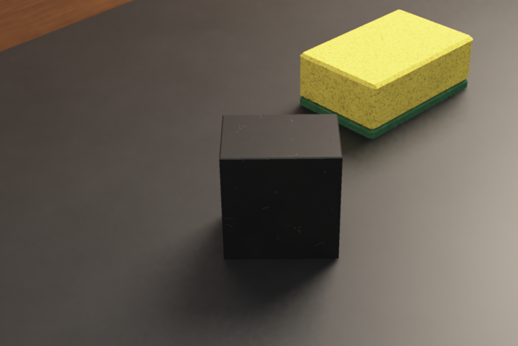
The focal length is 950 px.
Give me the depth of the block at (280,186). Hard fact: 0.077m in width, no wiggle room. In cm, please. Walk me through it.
Real size = 7.7 cm (given)
Edge pixels: (220, 187), (341, 186)
Size in pixels = sqrt((341 - 220)^2 + (187 - 186)^2) = 121 px
Distance = focal length * real size / size in pixels = 950 * 7.7 / 121 = 60.5 cm
